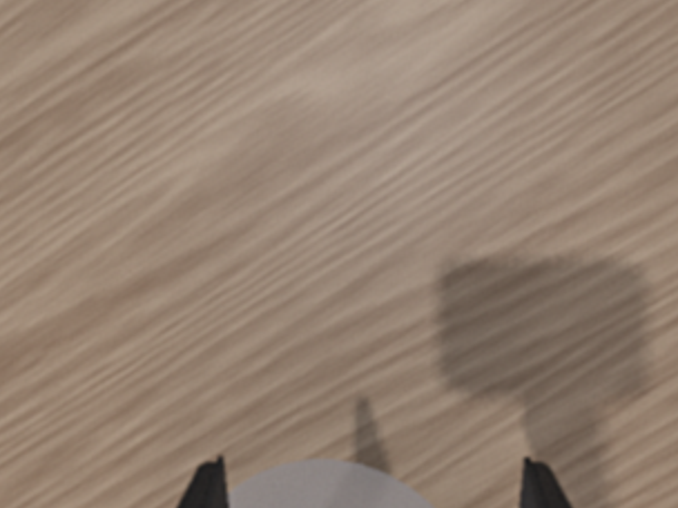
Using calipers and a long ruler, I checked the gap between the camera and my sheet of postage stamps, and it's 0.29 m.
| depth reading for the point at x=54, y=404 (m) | 0.225 |
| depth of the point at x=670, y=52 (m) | 0.195 |
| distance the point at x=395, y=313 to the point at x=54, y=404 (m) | 0.102 |
